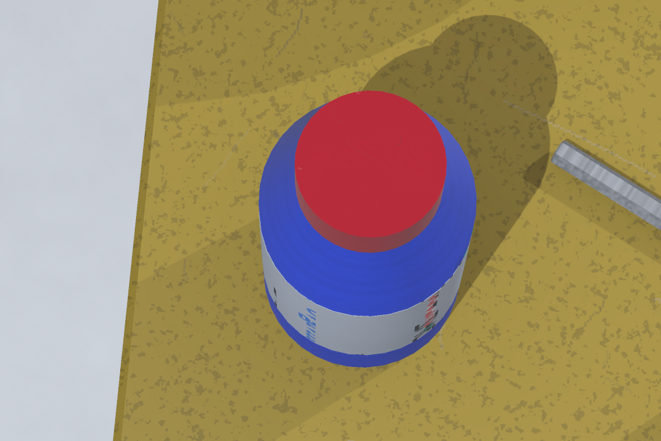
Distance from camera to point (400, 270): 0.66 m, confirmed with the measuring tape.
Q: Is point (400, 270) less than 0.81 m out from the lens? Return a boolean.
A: True
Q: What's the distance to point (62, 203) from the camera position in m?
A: 1.733 m
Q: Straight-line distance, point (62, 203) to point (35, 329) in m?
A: 0.082 m
